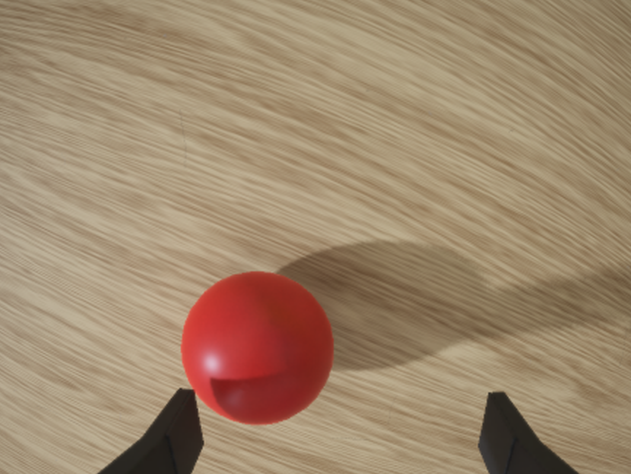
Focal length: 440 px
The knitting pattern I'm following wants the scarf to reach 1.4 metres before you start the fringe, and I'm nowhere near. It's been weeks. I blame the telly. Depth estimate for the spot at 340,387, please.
0.189 metres
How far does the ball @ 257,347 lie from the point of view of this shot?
0.129 metres
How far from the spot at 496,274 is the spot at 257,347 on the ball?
0.11 metres
